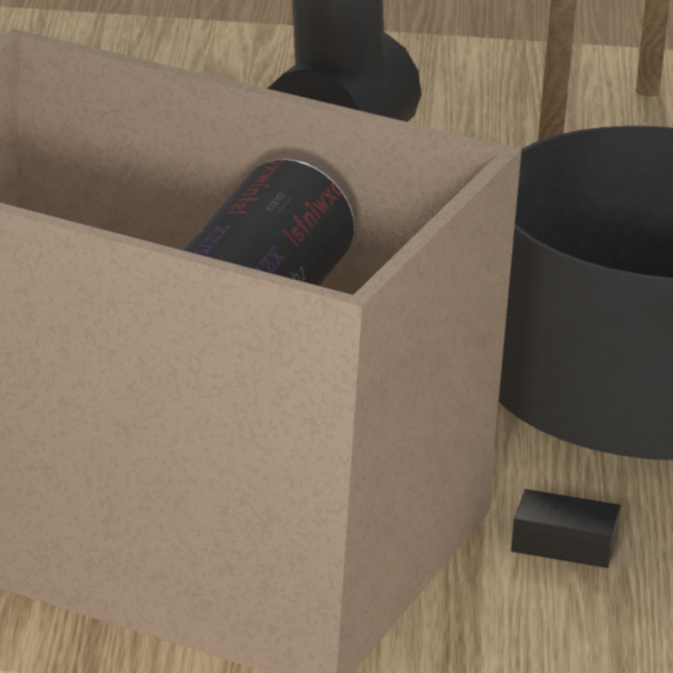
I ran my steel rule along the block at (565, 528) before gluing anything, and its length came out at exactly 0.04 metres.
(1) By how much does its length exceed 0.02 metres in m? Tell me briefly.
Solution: It works out to 0.02 metres.
